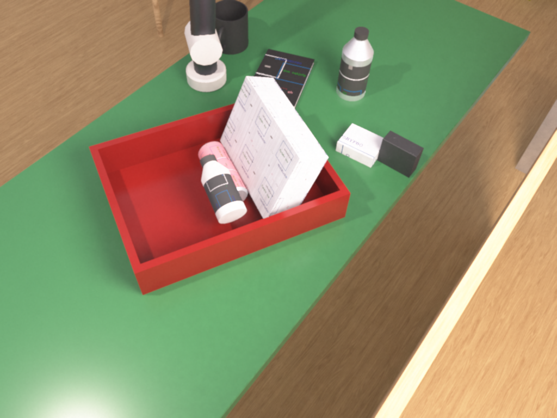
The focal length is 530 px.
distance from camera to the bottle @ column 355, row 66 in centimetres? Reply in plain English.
It's about 113 cm away.
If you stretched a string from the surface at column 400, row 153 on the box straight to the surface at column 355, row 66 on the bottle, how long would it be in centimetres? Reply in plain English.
22 cm or so.
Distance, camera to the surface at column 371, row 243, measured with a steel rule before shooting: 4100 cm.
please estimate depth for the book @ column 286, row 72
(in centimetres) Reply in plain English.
Depth: 124 cm.
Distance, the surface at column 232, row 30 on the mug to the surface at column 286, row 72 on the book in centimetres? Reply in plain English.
Just about 16 cm.
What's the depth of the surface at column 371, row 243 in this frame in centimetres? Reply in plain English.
About 195 cm, going by the photo. Is 4100 cm a typo?
